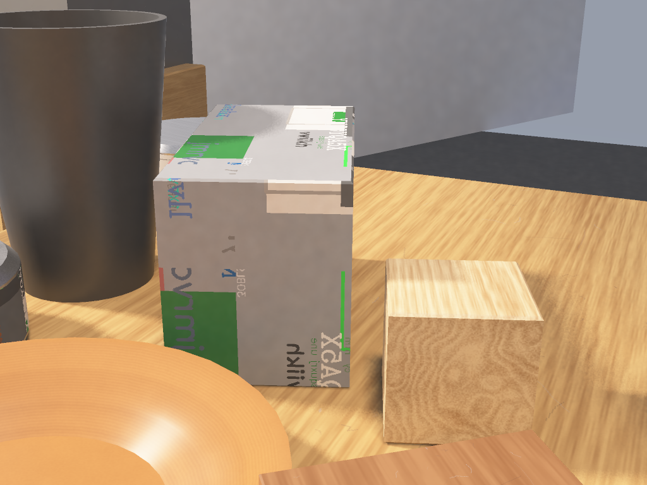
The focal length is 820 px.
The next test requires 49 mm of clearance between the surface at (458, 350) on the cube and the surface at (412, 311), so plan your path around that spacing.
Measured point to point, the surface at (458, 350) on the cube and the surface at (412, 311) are 18 mm apart.
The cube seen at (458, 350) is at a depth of 238 mm.
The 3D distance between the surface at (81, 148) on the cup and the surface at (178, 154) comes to 54 mm.
